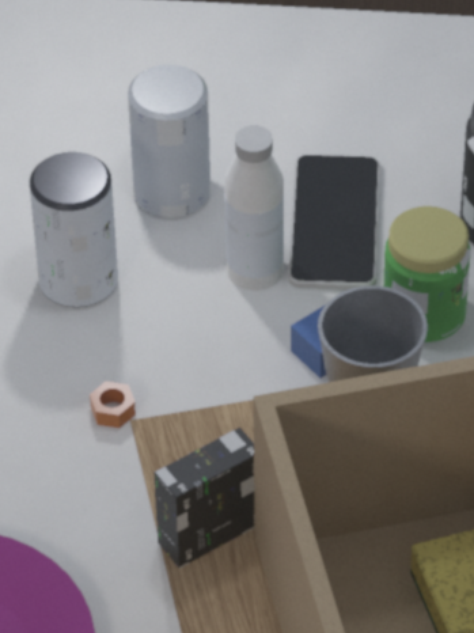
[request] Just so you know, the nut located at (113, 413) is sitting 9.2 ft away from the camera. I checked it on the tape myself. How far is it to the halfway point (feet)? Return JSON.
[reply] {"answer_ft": 4.6}
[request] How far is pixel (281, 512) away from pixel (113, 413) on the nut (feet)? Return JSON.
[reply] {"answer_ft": 1.1}
